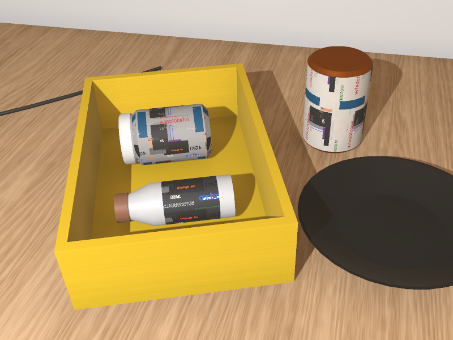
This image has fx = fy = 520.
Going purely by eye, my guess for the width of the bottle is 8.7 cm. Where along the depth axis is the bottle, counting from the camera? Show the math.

Real span ≈ 4.3 cm
Endpoints: (171, 181), (176, 223)
Span in the image = √((176 - 171)² + (223 - 181)²) = 42 px
Distance = focal length × real span / span in the image = 520 × 4.3 / 42 = 53.2 cm
